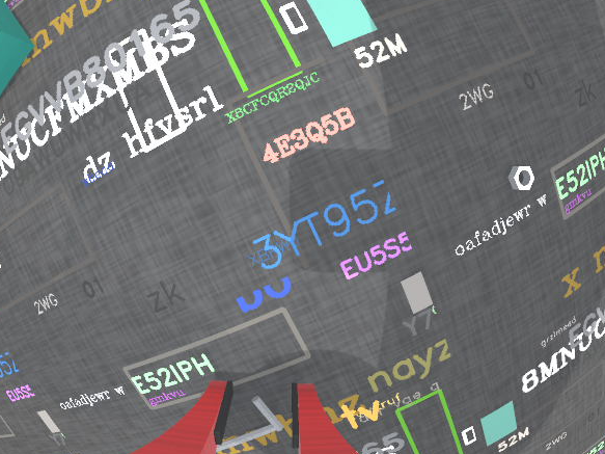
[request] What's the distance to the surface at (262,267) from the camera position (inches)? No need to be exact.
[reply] 5 in.
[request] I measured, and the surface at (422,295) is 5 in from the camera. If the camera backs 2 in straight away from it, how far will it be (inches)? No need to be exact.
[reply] 7 in.
